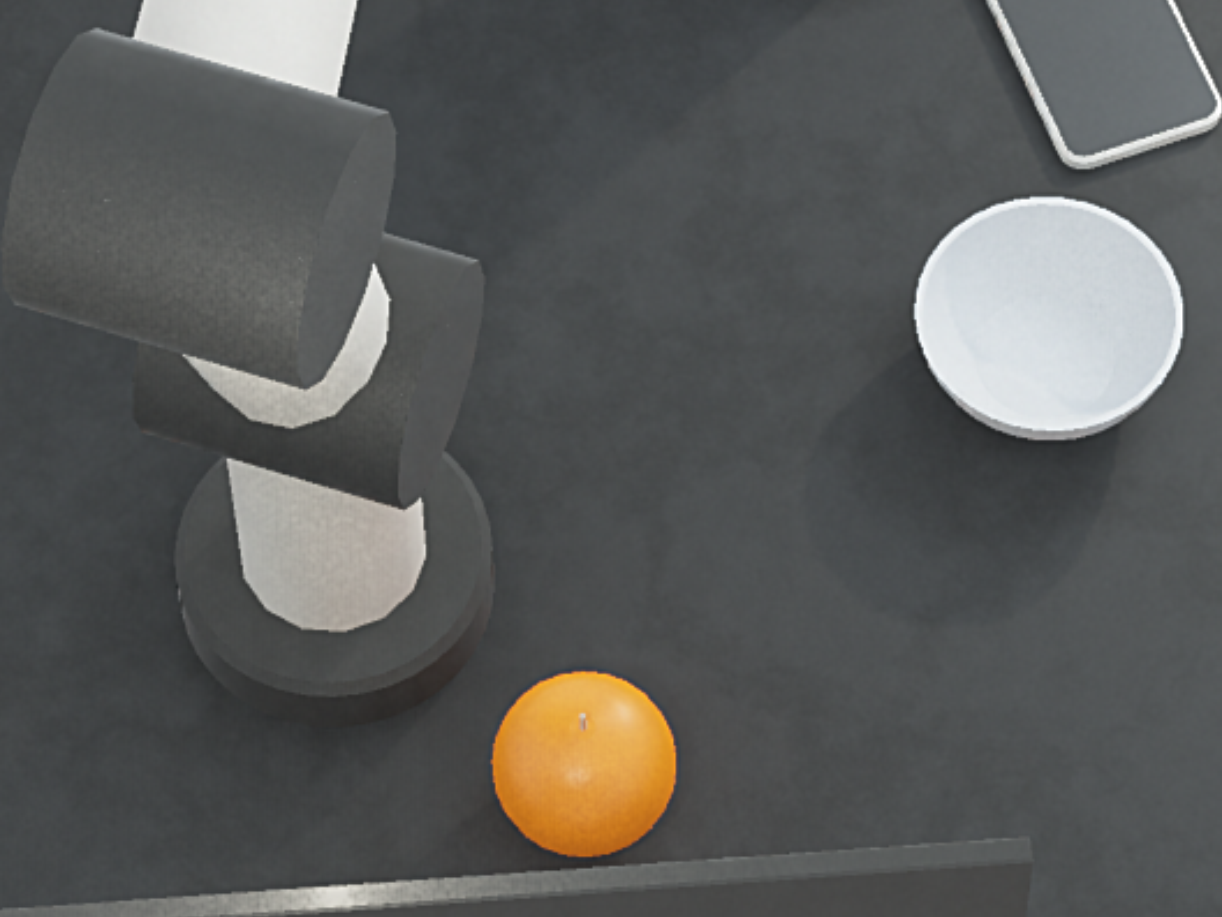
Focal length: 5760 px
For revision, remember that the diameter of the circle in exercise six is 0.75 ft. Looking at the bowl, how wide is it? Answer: about 0.3 ft
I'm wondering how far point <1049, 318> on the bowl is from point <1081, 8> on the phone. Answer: about 0.5 ft
